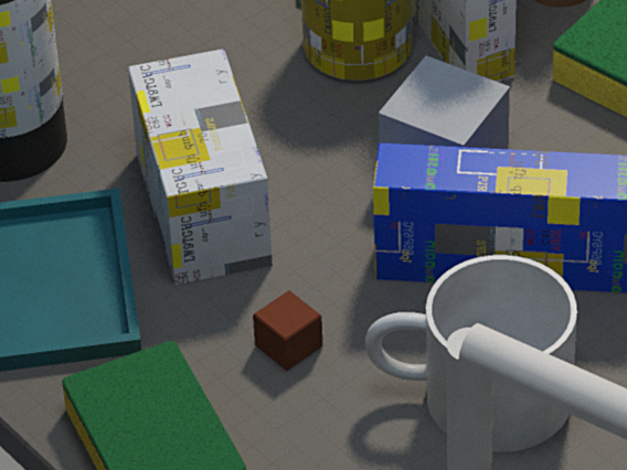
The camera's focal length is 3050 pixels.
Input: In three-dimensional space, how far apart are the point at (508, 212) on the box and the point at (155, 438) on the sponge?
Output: 0.26 meters.
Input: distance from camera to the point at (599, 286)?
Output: 1.89 meters.
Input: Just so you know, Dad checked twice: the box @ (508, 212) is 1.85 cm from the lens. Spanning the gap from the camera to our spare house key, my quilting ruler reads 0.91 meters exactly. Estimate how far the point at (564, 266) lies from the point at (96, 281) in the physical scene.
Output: 0.29 meters.
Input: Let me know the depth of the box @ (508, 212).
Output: I think there's been a mix-up: it looks like 1.85 meters, not 1.85 cm.
